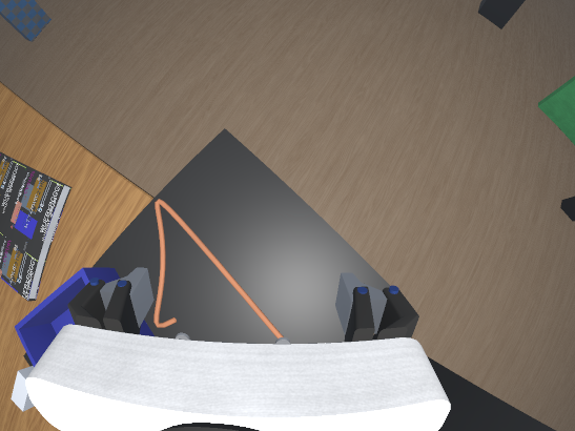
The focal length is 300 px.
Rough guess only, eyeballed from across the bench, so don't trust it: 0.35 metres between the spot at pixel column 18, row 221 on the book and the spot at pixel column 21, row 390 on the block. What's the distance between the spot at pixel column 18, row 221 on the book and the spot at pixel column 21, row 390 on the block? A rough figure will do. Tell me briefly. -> ~0.23 metres
